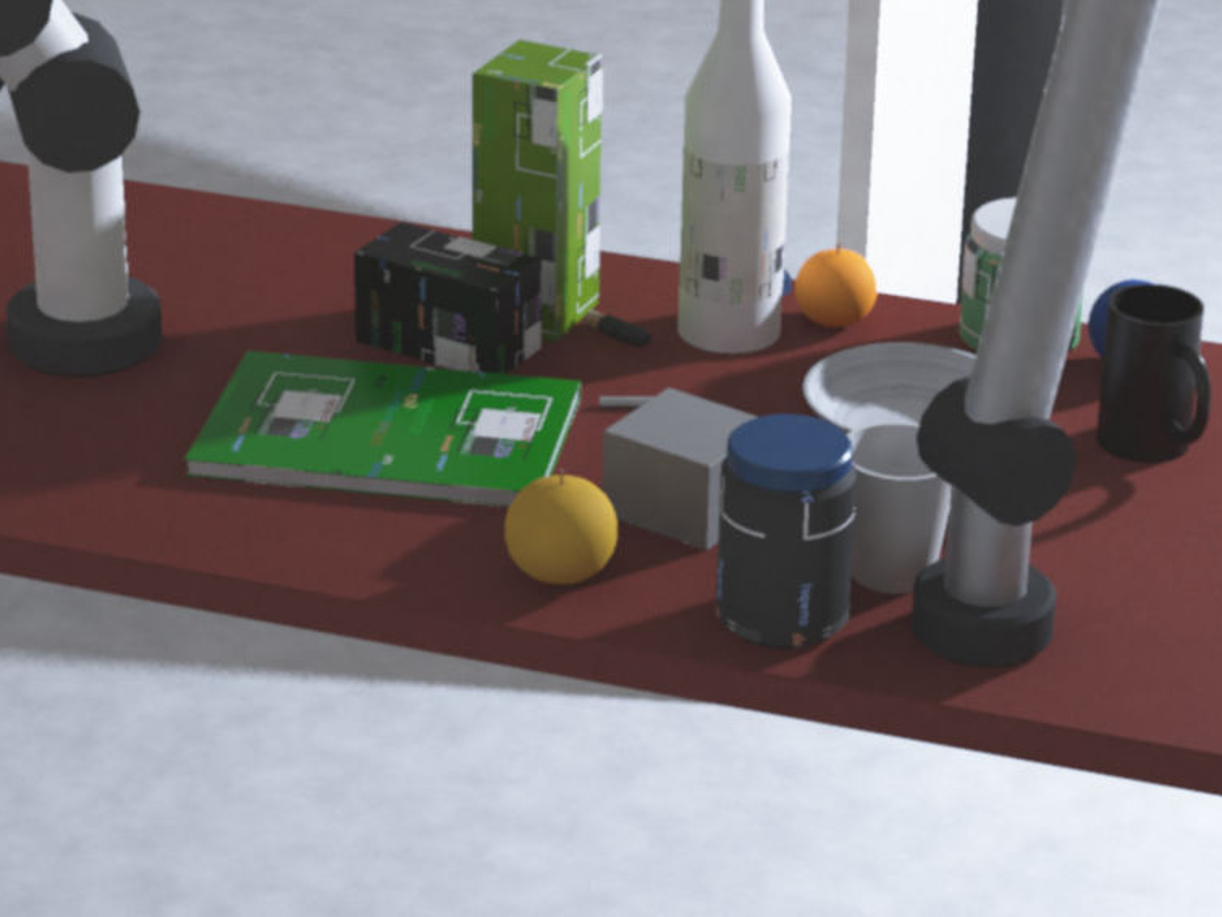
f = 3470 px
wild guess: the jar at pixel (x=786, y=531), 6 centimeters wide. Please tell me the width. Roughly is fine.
about 8 centimeters
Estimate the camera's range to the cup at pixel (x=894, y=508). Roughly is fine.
about 220 centimeters
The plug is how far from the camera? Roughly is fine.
about 255 centimeters
